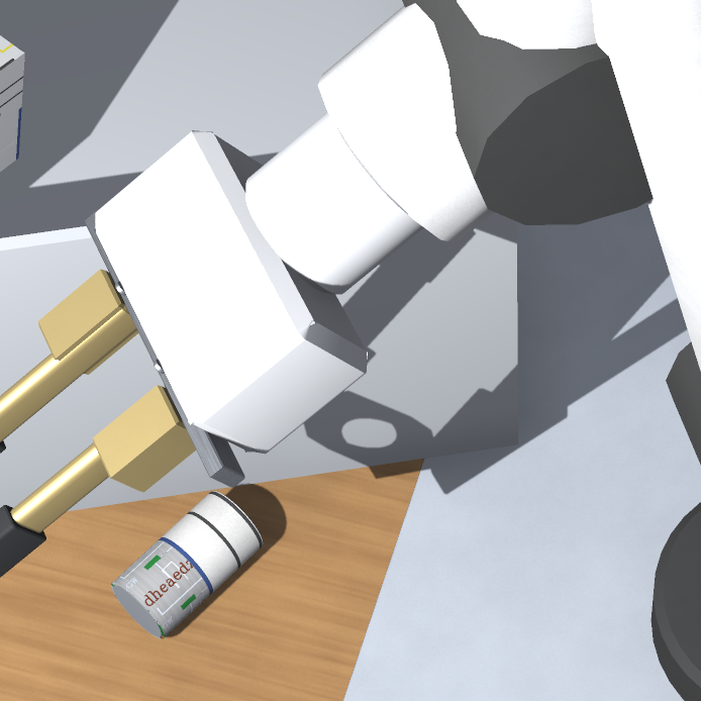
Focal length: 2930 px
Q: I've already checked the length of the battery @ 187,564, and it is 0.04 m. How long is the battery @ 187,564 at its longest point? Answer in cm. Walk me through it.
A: Real span = 4.0 cm, as given
Answer: 4.0 cm
